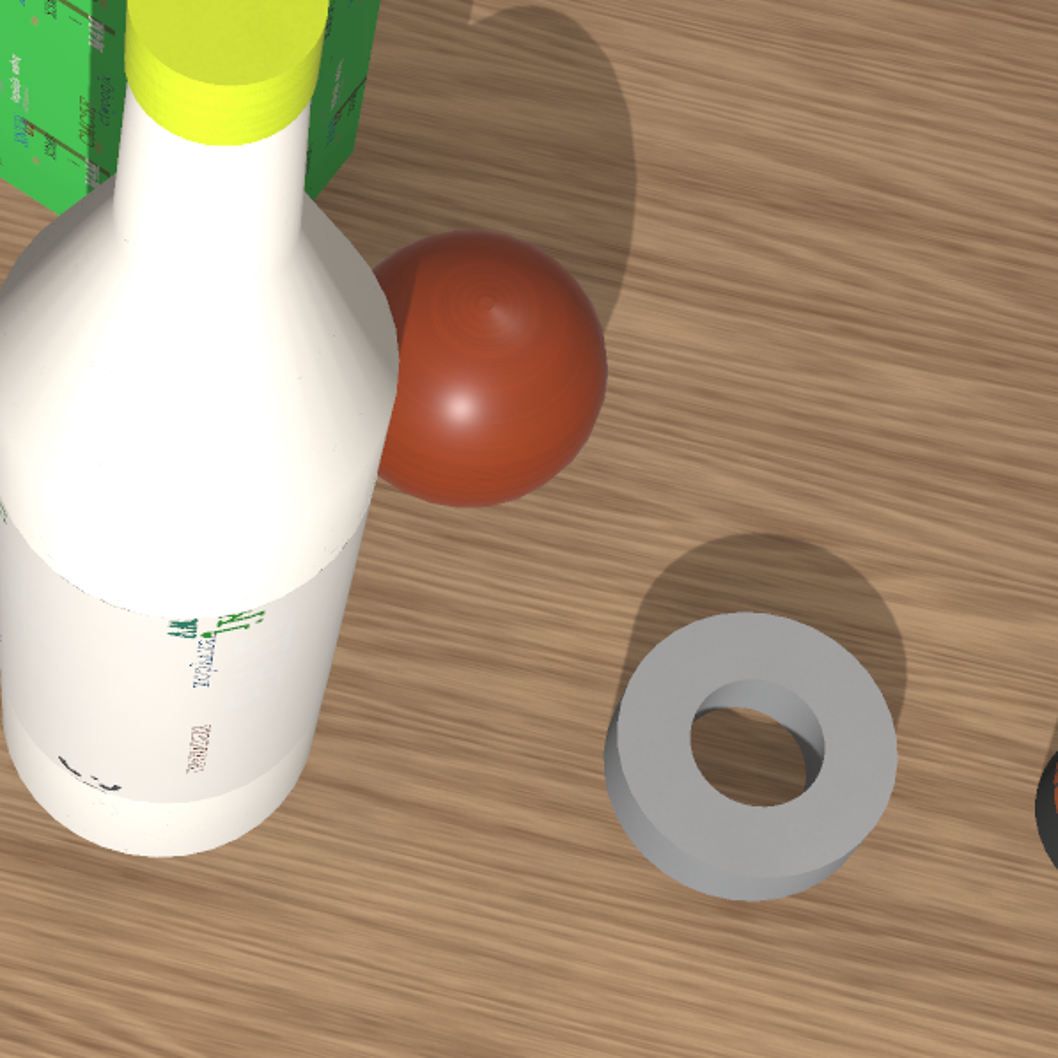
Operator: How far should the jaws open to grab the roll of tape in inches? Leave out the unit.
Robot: 2.6
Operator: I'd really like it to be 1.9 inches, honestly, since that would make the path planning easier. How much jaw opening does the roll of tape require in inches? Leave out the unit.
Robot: 2.6
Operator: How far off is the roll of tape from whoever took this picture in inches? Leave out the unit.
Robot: 28.3
